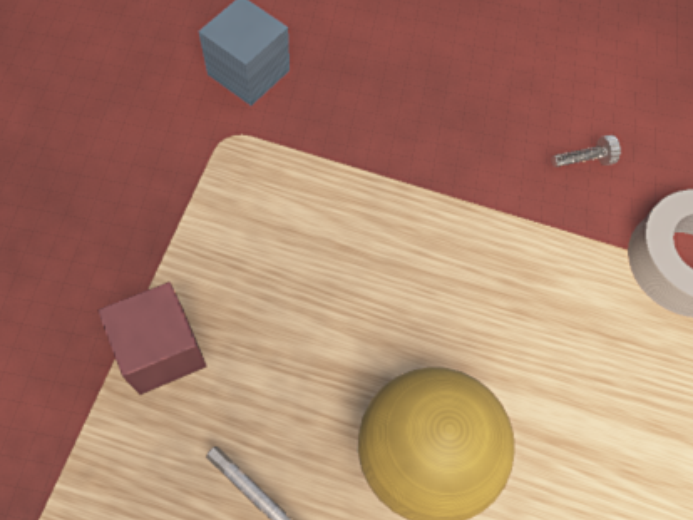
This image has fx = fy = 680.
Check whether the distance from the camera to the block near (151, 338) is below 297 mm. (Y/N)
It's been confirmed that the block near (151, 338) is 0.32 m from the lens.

N

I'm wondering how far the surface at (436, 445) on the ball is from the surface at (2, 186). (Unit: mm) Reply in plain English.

It comes to 288 mm.

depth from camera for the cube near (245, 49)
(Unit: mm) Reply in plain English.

398 mm.

